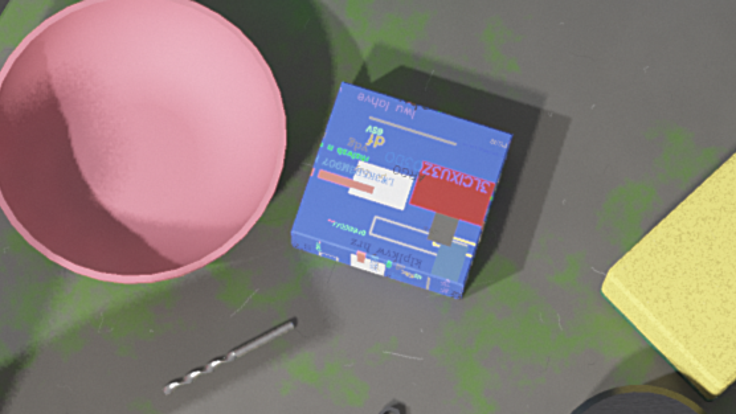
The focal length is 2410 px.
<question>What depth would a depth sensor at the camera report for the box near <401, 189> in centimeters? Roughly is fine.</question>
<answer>Close to 111 cm.</answer>
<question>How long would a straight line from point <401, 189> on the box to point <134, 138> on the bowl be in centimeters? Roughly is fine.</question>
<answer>approx 13 cm</answer>
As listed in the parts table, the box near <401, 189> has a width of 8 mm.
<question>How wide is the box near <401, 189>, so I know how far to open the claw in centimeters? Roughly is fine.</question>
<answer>I think there's been a mix-up: it looks like 8 cm, not 8 mm.</answer>
